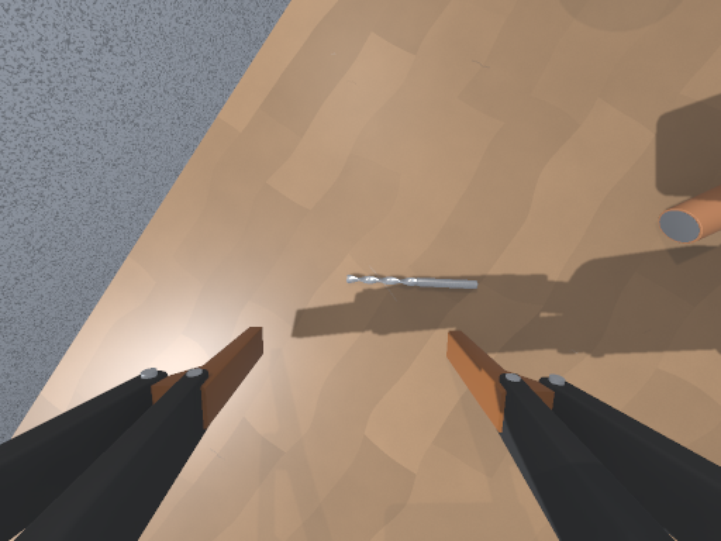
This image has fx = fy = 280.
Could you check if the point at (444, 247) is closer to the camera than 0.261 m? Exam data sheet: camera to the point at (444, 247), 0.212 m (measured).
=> yes
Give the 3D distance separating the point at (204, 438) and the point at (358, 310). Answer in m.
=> 0.166
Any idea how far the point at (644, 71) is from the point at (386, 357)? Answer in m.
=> 0.277
